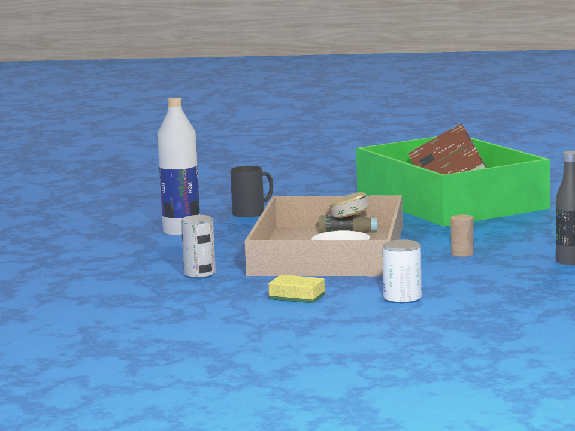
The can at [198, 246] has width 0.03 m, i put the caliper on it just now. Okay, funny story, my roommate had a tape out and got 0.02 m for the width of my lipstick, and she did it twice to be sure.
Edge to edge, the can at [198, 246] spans 0.03 m.
